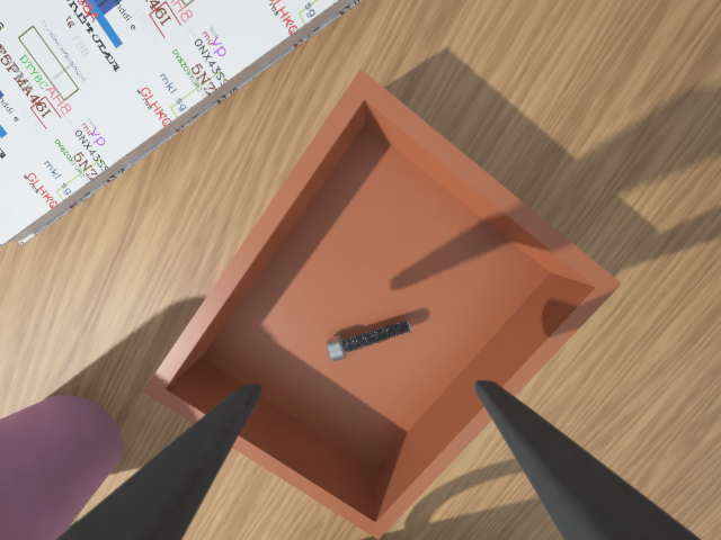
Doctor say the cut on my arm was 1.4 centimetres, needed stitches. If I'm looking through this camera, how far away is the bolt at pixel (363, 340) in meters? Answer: 0.153 m.
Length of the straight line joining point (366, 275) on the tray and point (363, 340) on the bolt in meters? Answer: 0.033 m.
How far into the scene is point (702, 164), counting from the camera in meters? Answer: 0.146 m.
